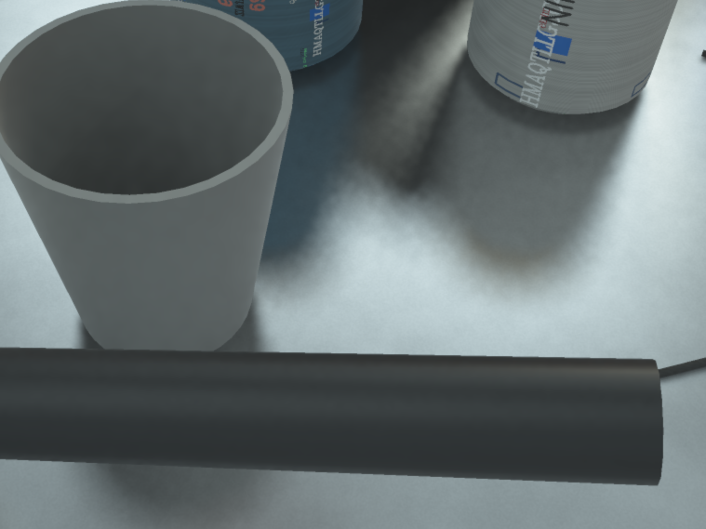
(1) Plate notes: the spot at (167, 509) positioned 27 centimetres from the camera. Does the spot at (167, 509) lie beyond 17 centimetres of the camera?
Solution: yes
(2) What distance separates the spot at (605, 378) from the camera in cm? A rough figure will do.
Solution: approximately 15 centimetres
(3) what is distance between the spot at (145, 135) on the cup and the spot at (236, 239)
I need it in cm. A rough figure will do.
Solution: approximately 6 centimetres
